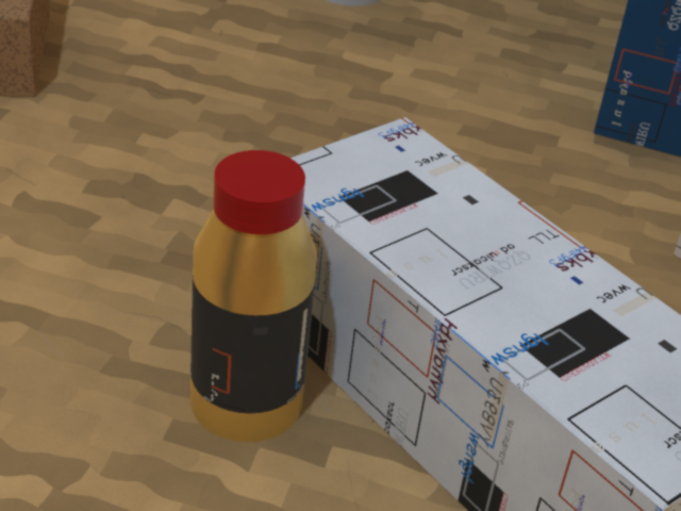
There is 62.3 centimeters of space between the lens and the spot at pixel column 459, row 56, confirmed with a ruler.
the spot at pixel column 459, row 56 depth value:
62.3 centimeters
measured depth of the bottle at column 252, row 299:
36.4 centimeters
